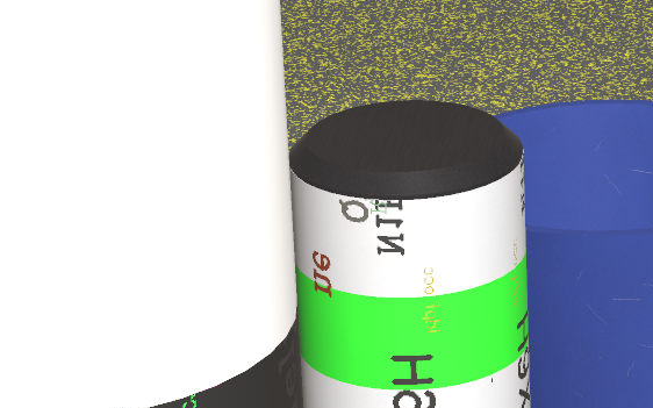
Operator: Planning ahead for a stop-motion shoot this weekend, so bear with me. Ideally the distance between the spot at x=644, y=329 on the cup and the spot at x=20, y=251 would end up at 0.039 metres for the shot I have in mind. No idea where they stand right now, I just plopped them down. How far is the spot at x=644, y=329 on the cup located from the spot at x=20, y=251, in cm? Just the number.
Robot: 26.3
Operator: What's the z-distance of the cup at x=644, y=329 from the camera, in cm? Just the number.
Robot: 78.6
